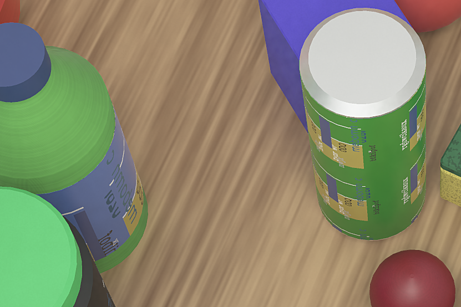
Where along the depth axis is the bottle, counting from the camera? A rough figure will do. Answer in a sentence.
The camera is 0.67 m from the bottle.

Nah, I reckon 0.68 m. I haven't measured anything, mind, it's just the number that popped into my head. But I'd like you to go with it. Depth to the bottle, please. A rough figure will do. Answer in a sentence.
It's roughly 0.67 m from the lens.

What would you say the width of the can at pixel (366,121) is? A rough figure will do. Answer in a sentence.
It measures about 0.05 m.

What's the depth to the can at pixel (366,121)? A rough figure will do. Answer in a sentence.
The camera is 0.66 m from the can at pixel (366,121).

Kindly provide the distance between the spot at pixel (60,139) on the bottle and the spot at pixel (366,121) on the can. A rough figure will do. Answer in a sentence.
I get 0.13 m.

